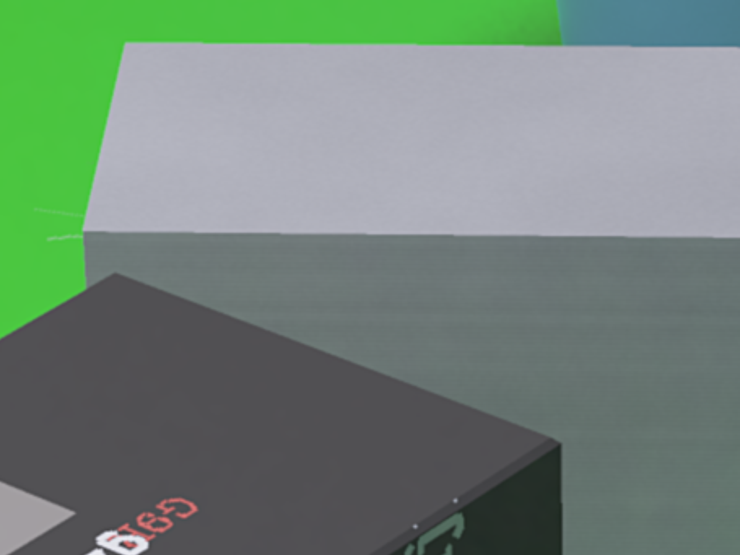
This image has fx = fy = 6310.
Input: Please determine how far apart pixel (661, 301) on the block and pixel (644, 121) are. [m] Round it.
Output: 0.03 meters
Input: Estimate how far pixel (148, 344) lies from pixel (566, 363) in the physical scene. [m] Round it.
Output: 0.07 meters
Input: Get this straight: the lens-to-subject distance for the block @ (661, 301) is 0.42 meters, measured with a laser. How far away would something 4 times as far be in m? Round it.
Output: 1.68 meters
